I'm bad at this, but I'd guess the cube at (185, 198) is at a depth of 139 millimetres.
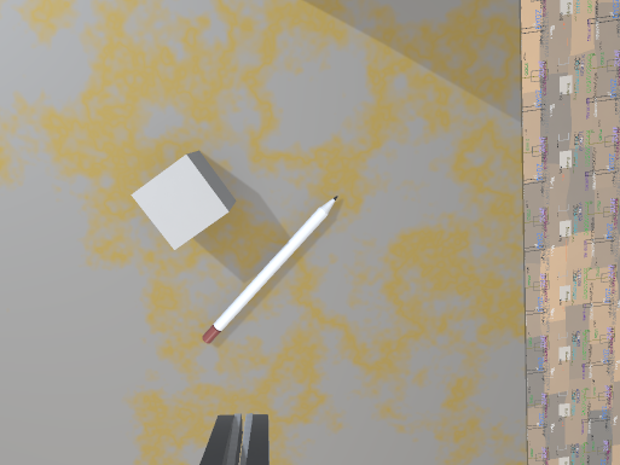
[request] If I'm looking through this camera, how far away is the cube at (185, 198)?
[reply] Approximately 262 millimetres.
